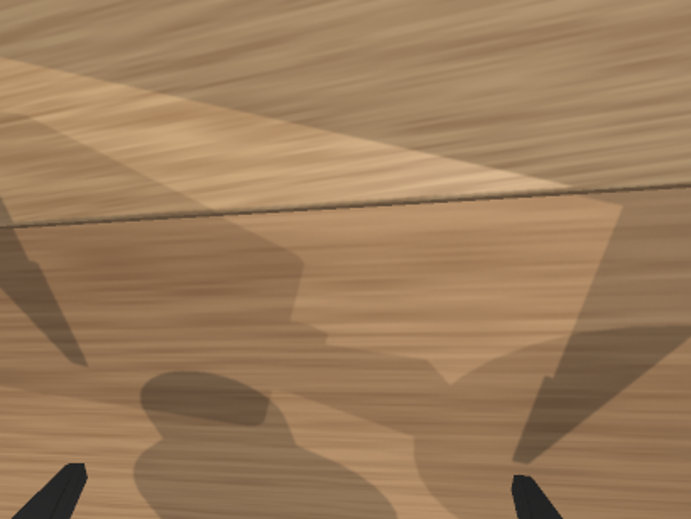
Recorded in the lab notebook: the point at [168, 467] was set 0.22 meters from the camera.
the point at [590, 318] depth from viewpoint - 0.141 meters
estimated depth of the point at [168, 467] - 0.22 meters
